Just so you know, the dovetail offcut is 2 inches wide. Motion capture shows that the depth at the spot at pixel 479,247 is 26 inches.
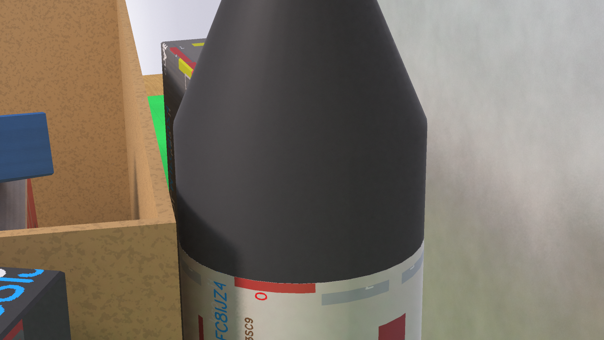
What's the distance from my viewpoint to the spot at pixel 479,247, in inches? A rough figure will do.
26
